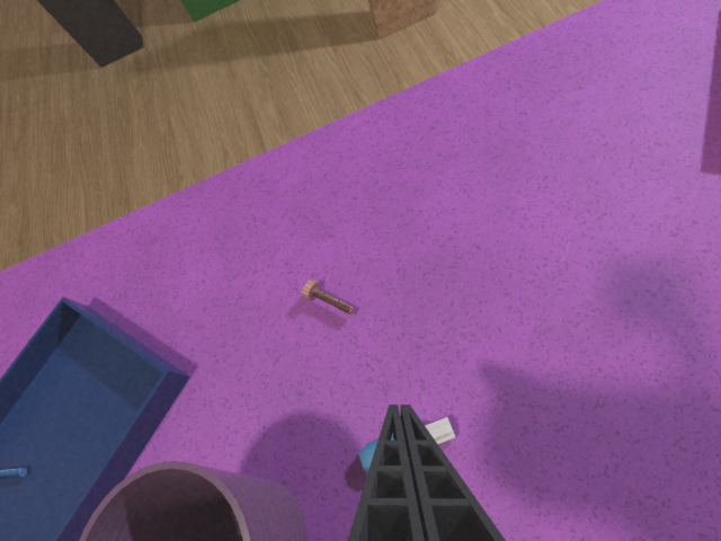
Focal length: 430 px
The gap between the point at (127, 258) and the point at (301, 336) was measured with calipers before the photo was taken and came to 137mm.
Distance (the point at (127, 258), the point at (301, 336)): 137mm
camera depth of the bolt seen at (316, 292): 230mm
